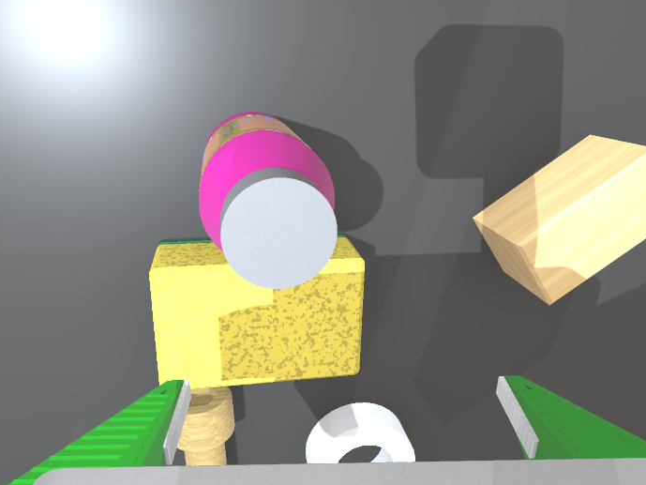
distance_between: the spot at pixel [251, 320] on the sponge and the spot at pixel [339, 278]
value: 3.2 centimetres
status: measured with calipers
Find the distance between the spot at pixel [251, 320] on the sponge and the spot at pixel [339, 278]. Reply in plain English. The straight-line distance between the spot at pixel [251, 320] on the sponge and the spot at pixel [339, 278] is 3.2 centimetres.
